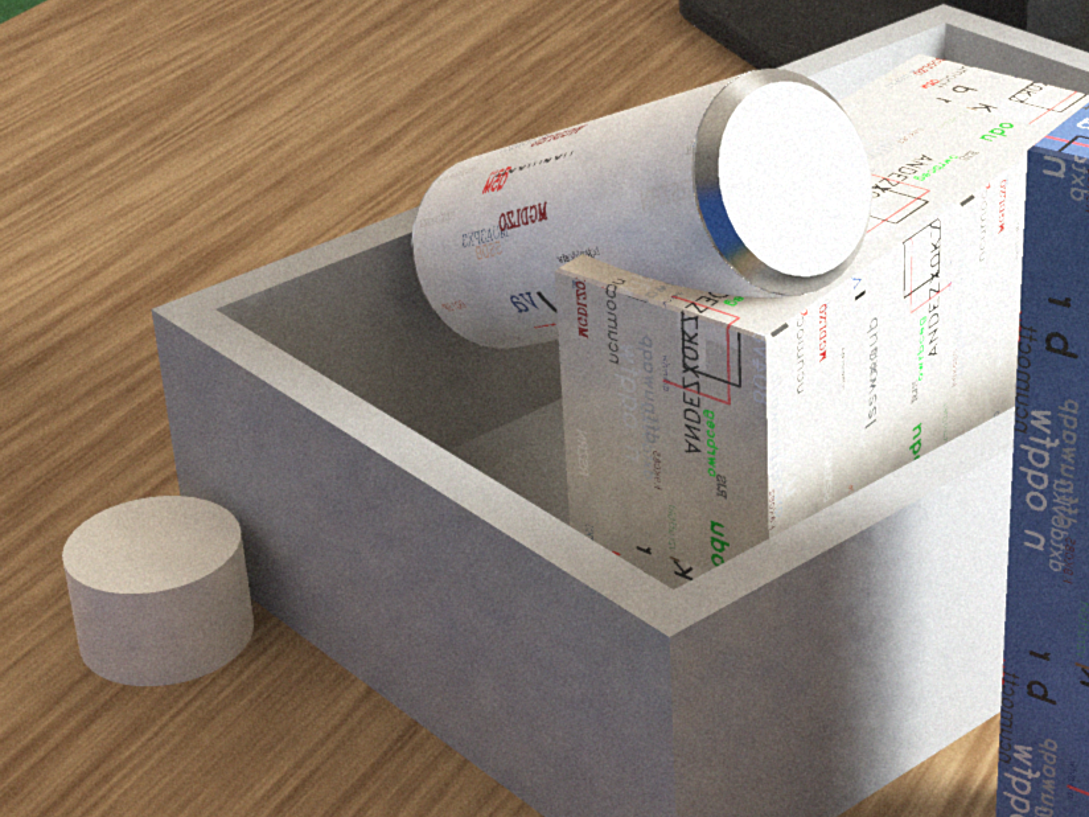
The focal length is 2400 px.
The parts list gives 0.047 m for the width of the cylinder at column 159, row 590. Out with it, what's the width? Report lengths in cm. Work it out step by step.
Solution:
Physical size ≈ 4.7 cm (from the question)
Answer: 4.7 cm
